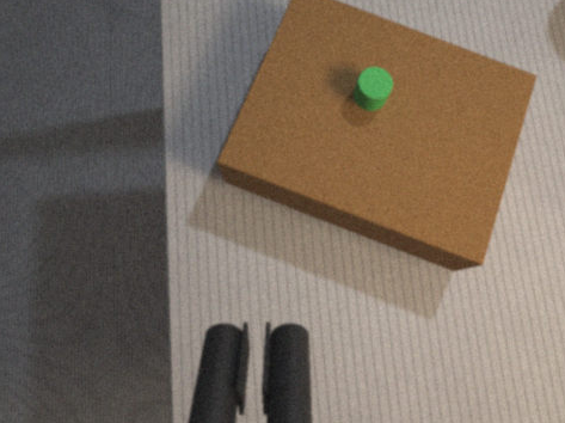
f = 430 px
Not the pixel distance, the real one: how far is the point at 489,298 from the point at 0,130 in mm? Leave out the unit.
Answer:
1450
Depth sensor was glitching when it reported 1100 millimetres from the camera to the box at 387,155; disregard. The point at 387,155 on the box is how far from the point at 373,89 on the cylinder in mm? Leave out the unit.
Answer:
52
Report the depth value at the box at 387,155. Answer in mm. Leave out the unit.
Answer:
336
